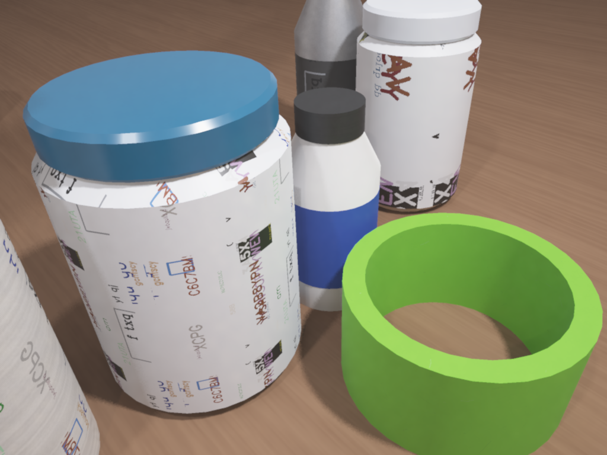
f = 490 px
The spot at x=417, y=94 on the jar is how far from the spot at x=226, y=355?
About 170 millimetres, straight-line.

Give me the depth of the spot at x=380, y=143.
288 millimetres.

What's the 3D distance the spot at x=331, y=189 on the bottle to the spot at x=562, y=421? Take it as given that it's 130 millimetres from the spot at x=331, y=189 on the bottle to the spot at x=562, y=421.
Using the given value, 130 millimetres.

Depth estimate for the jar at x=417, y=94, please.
Depth: 267 millimetres.

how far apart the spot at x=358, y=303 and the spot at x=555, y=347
Straight line: 67 millimetres.

